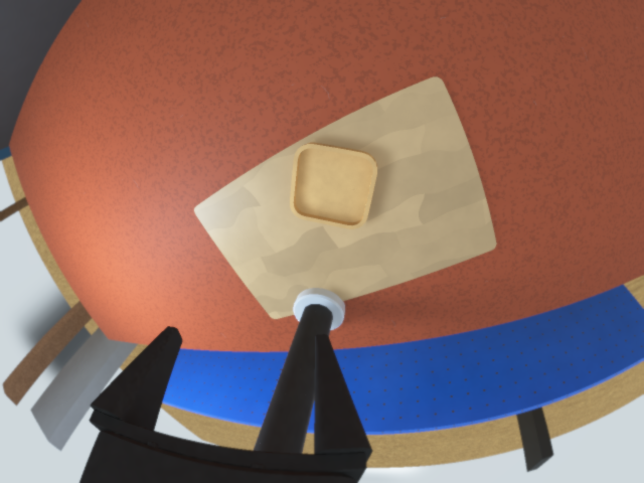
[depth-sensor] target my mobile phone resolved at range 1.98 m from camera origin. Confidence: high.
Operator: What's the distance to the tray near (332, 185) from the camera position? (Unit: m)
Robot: Around 0.36 m
